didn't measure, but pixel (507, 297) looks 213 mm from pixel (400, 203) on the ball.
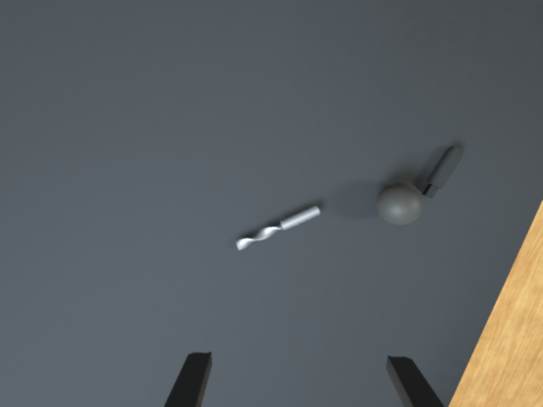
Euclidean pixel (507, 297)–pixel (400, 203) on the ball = 1199 mm.
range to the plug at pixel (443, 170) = 262 mm.
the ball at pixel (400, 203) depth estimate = 240 mm.
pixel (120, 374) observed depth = 326 mm.
